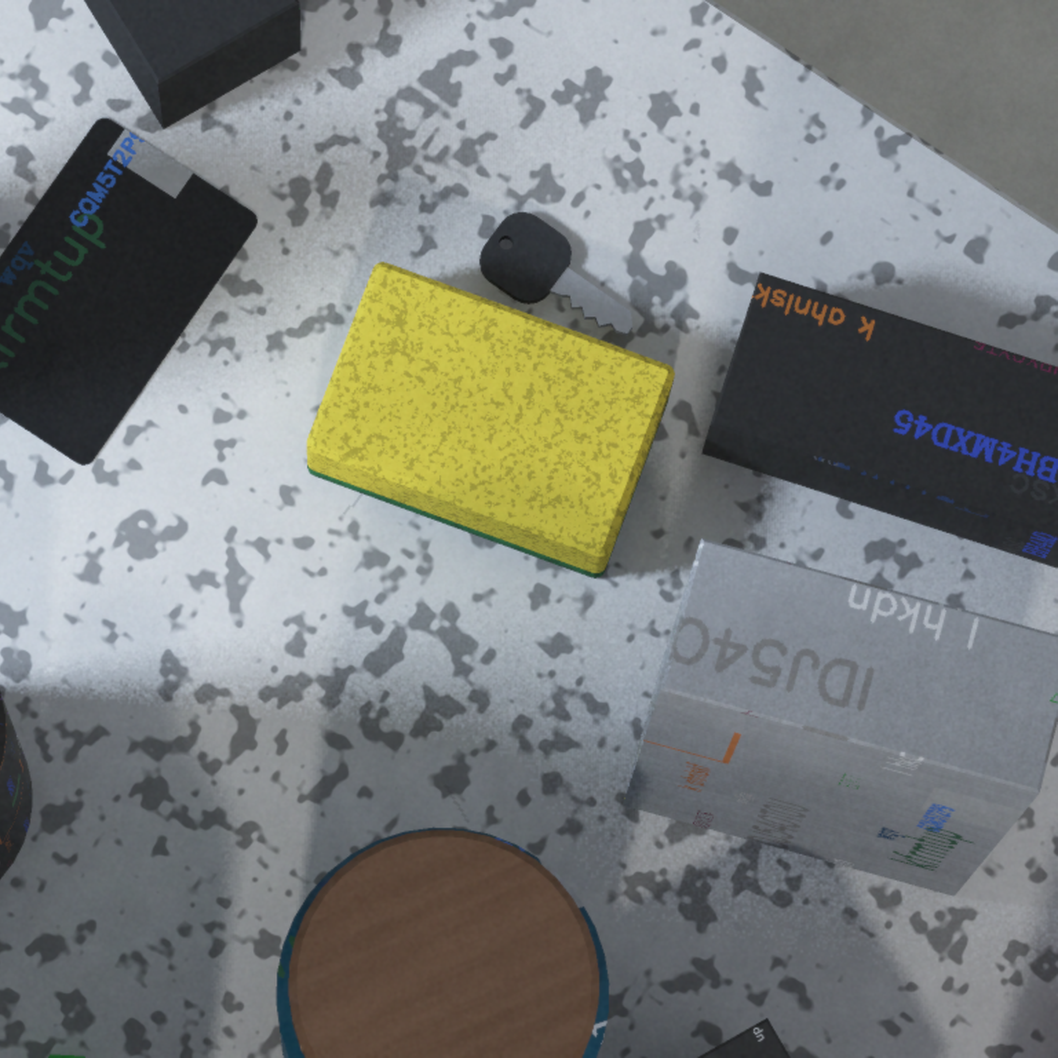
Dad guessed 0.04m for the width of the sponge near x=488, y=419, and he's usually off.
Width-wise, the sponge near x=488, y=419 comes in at 0.06m.
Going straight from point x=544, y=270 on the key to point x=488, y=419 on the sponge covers 0.06m.
